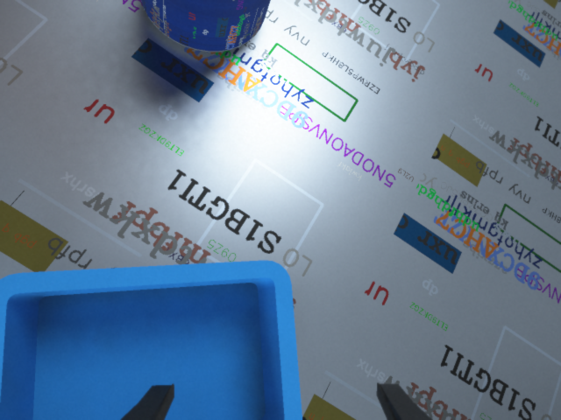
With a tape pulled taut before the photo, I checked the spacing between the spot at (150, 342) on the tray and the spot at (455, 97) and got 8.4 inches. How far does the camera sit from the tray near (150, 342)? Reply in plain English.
The depth is 6.6 inches.
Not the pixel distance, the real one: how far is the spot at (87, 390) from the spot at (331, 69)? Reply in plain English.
Straight line: 7.6 inches.
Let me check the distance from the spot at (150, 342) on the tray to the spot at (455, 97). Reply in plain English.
8.4 inches
